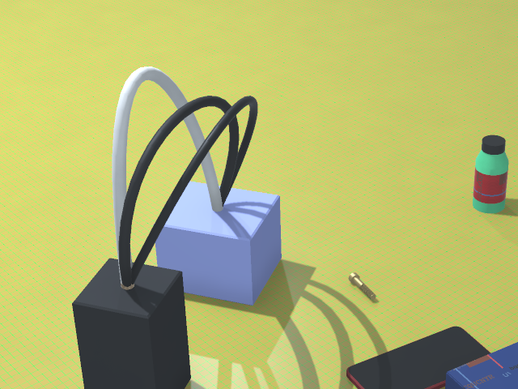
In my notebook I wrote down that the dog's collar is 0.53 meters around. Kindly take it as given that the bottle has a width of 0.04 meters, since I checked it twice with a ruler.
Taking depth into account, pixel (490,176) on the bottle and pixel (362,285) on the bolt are 0.24 meters apart.
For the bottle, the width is 0.04 meters.
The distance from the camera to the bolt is 1.33 meters.
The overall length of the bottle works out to 0.1 meters.
